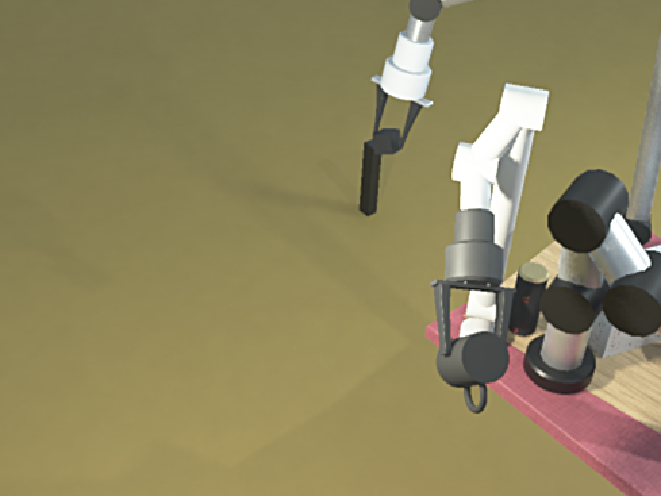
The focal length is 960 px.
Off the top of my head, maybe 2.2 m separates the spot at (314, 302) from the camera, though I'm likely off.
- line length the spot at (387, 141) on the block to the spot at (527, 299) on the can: 0.4 m
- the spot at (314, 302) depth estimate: 2.7 m
